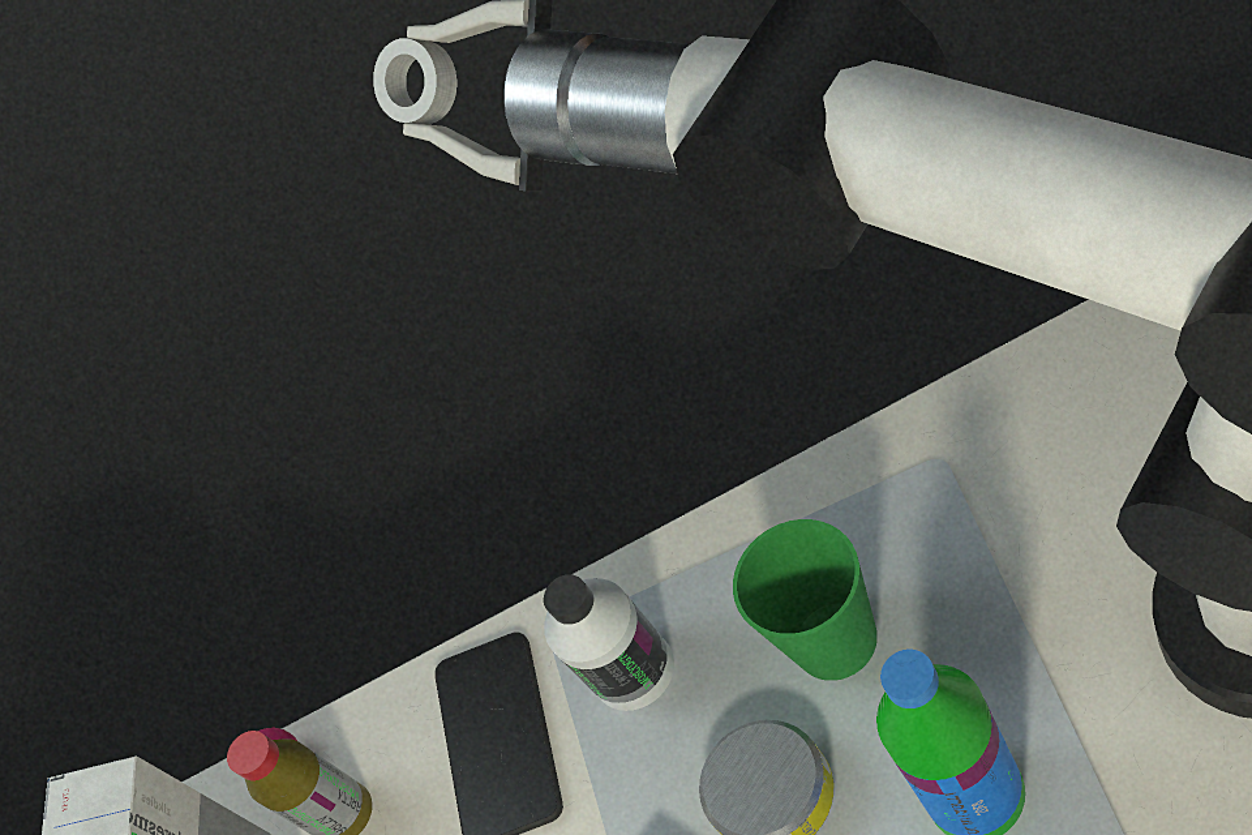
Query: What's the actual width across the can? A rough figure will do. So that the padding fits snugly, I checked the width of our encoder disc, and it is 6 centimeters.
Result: 9 centimeters
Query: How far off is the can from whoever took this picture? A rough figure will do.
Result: 112 centimeters
